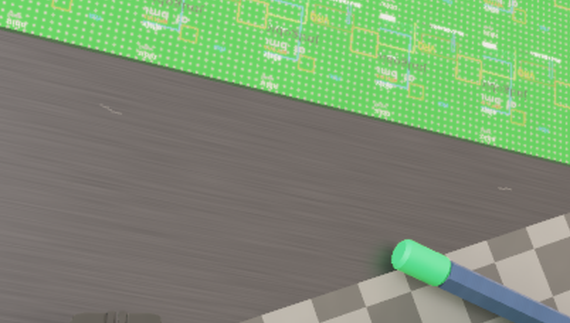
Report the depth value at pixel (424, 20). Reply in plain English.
Close to 125.8 centimeters.
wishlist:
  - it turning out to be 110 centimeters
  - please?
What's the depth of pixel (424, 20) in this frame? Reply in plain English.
125.8 centimeters, roughly.
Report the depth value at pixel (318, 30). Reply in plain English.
Approximately 117.6 centimeters.
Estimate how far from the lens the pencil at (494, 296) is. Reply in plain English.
Around 19.2 centimeters.
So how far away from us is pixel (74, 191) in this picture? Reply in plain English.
It's about 16.7 centimeters away.
